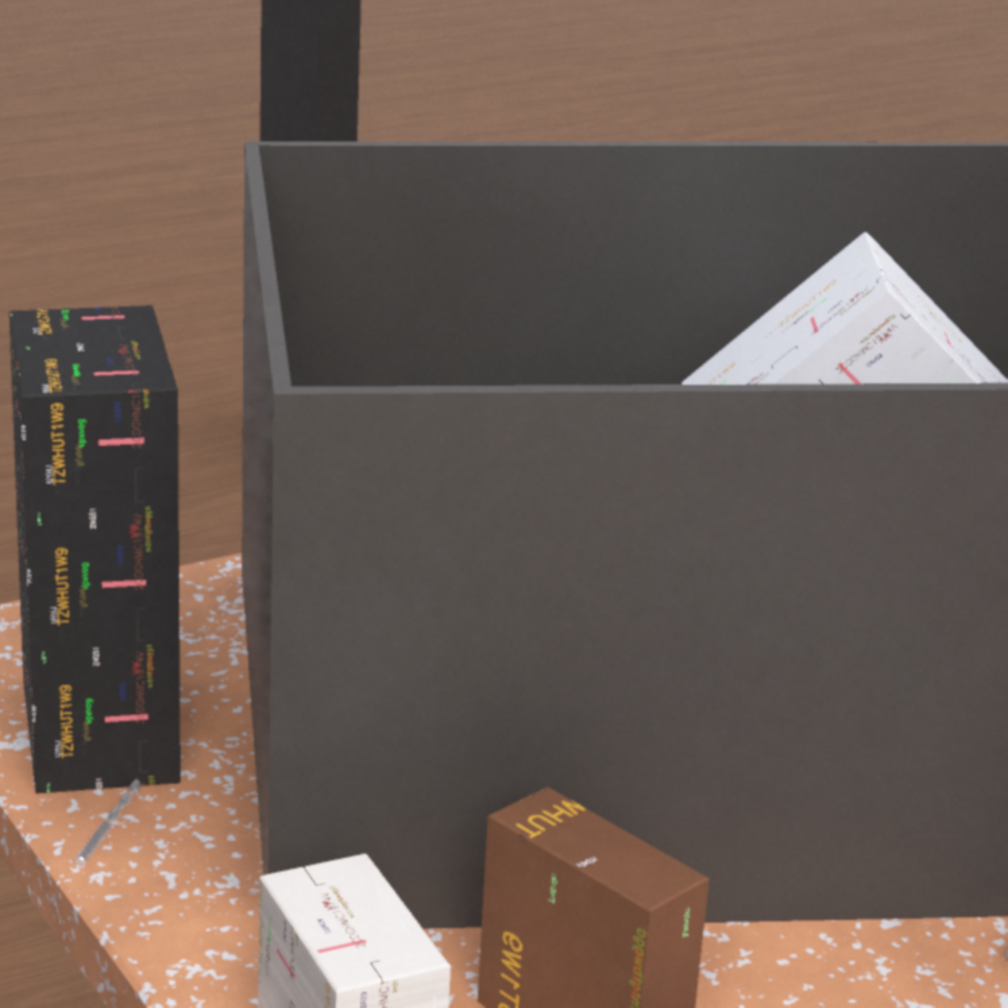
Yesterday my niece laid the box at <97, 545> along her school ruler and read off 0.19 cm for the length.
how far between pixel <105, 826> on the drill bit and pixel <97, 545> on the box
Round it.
11 cm
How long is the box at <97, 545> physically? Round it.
0.19 cm can't be right. It looks like about 20 cm.
